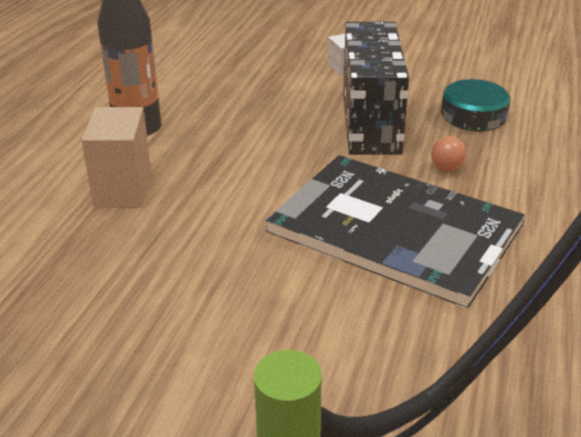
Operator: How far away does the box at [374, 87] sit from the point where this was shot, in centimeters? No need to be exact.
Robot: ~90 cm
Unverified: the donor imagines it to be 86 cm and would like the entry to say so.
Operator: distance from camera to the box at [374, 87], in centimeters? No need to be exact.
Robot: ~90 cm
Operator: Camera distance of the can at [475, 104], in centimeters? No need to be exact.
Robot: ~98 cm
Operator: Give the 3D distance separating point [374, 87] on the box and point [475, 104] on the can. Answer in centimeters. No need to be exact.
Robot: ~15 cm
